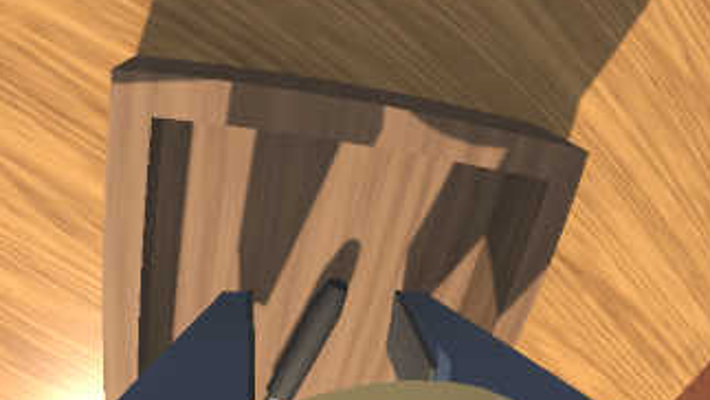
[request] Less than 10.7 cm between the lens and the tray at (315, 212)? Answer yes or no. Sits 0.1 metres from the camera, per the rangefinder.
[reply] Yes
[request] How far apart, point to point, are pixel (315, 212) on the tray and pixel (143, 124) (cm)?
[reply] 3.8 cm
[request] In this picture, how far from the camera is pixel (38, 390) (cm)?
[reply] 10.6 cm
